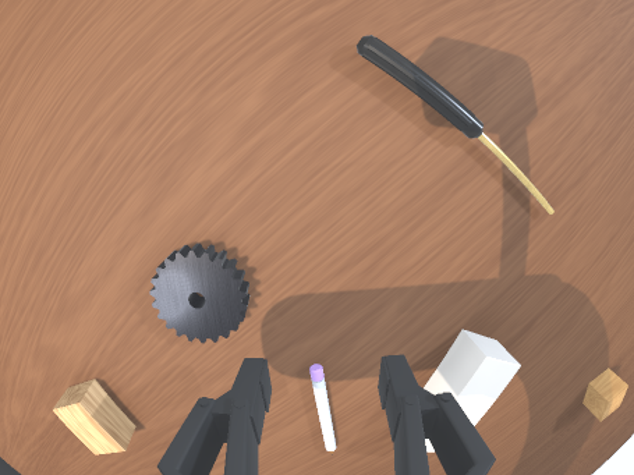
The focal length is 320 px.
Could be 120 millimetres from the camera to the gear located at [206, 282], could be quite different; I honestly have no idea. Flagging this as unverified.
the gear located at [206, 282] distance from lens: 150 millimetres
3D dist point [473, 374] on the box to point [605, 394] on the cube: 244 millimetres
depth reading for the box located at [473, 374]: 162 millimetres
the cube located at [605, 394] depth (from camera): 211 millimetres
